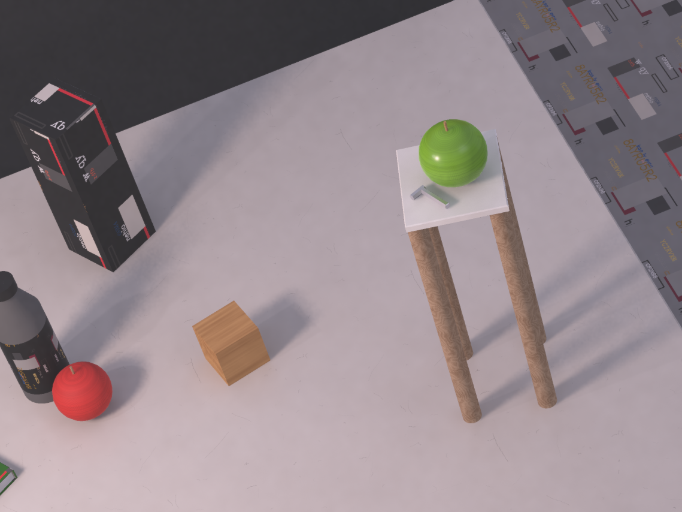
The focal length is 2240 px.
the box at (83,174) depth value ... 2.34 m
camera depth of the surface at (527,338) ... 2.09 m
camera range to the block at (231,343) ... 2.24 m
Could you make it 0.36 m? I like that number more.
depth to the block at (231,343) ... 2.24 m
